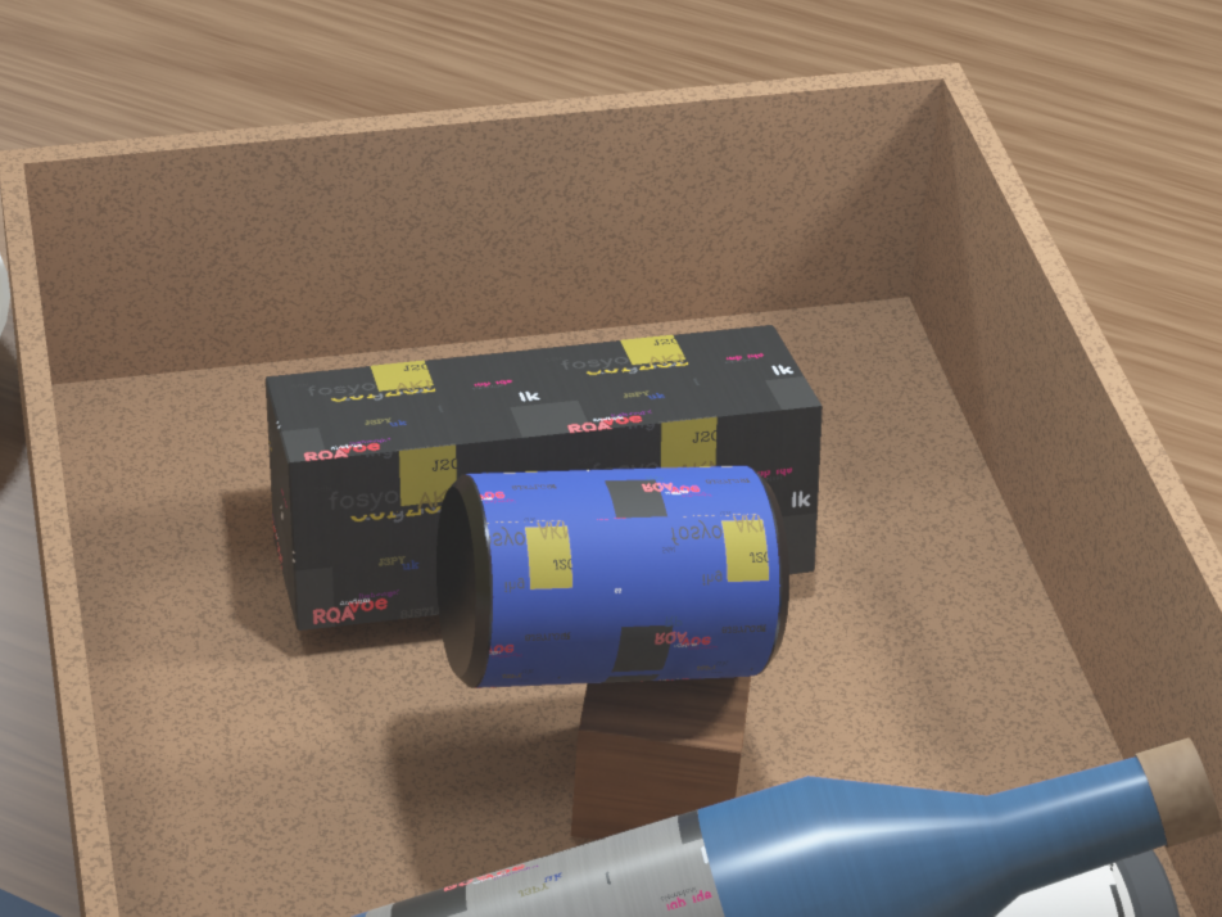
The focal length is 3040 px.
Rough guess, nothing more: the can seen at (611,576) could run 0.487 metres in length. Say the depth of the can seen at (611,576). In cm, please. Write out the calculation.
Actual size ≈ 12.4 cm
Edges: (436, 582), (789, 568)
Size in pixels = sqrt((789 - 436)^2 + (582 - 568)^2) = 353 px
Depth = focal length * actual size / size in pixels = 3040 * 12.4 / 353 = 106.8 cm
